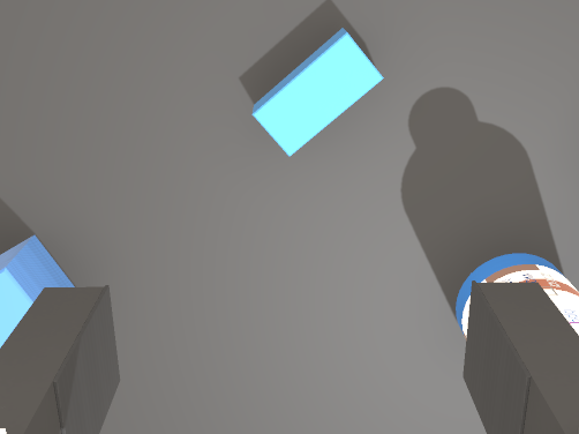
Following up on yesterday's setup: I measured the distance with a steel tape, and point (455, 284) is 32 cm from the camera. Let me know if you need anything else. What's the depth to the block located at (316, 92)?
26.8 cm
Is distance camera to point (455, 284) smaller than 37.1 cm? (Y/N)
Y
